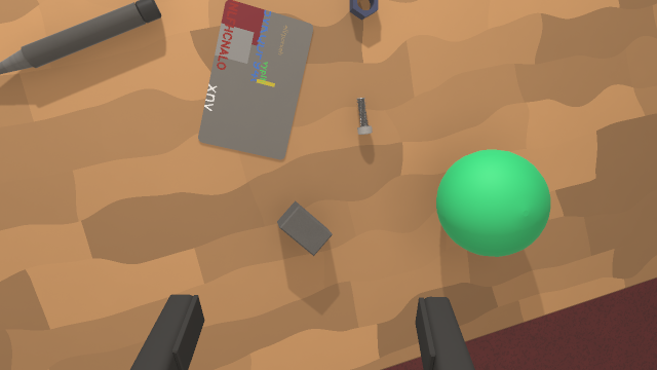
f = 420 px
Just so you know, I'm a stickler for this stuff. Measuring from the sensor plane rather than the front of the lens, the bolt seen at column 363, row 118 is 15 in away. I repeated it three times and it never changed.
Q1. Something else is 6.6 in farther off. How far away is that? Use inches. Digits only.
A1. 21.6

